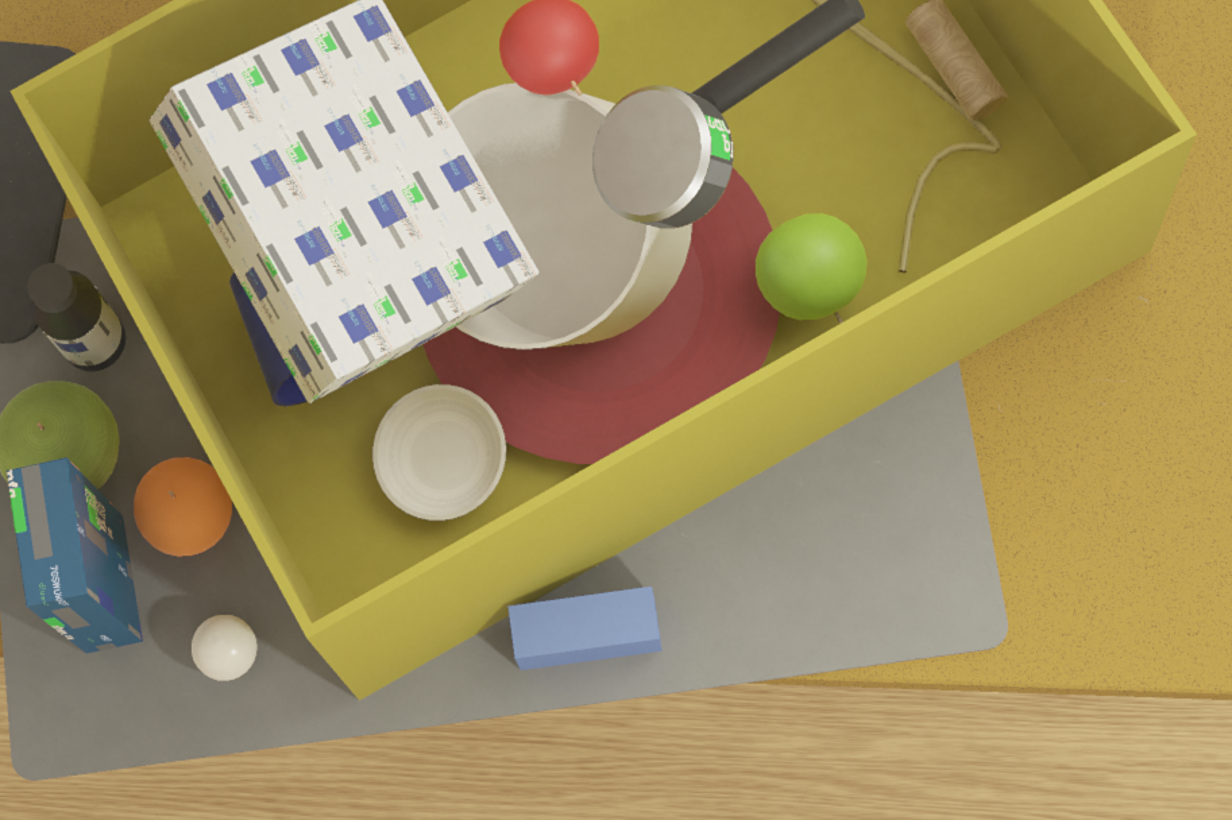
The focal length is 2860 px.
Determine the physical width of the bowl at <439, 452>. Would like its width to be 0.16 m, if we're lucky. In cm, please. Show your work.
Depth ≈ 189.3 cm
Edges: (376, 473), (502, 431)
Size in the image = √((502 − 376)² + (473 − 431)²) = 133 px
Physical size = depth × size in the image ÷ focal length = 189.3 × 133 ÷ 2860 = 8.8 cm
